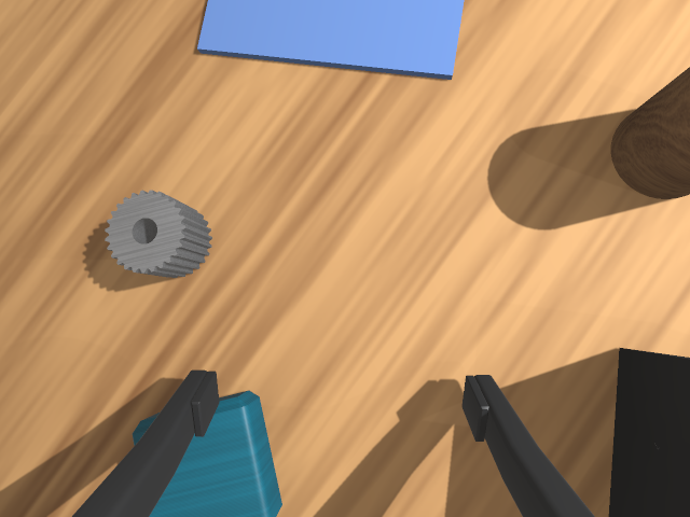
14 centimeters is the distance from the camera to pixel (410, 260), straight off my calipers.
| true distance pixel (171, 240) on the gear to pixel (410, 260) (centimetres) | 7.8 |
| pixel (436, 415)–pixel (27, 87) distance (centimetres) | 20 |
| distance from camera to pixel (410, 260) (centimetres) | 14 |
